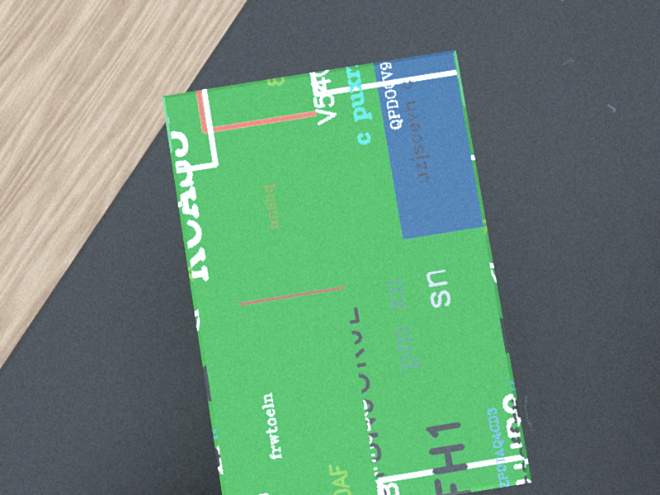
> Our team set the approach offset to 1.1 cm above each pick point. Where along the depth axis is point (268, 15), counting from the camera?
Roughly 47.9 cm.
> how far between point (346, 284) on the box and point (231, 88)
Roughly 4.8 cm.
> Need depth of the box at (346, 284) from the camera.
Roughly 30.9 cm.
